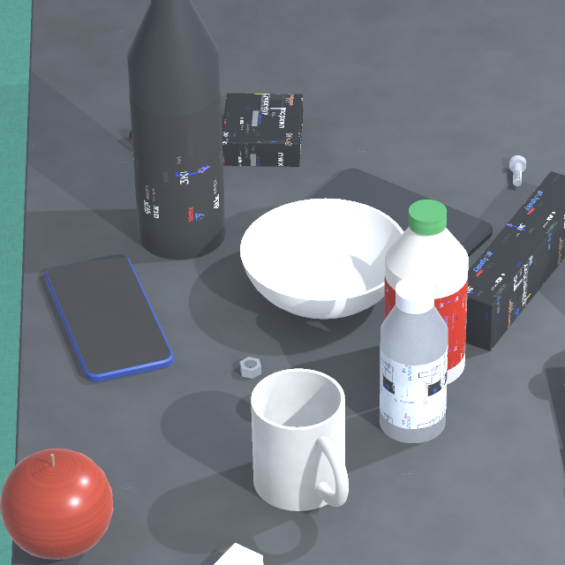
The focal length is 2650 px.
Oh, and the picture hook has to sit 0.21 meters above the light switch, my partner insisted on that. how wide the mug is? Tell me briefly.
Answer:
roughly 0.07 meters
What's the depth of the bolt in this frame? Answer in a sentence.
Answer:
I'd estimate 2.36 meters.
